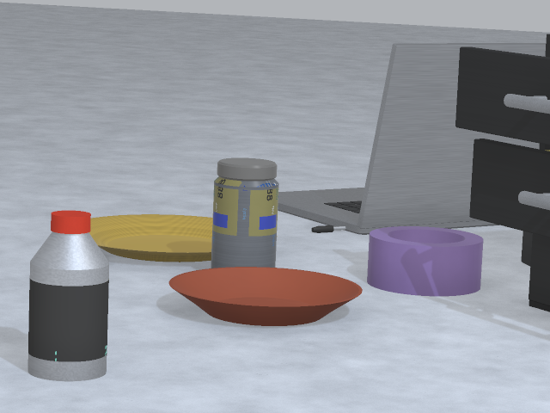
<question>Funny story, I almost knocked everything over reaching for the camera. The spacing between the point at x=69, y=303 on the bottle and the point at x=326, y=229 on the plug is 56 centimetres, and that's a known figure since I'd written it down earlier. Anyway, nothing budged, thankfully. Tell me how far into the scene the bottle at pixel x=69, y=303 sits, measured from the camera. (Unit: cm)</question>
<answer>104 centimetres.</answer>
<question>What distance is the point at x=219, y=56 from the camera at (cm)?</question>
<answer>346 centimetres.</answer>
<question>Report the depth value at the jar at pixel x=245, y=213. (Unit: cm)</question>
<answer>133 centimetres.</answer>
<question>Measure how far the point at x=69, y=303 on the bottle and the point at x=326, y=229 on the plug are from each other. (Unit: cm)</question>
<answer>56 centimetres.</answer>
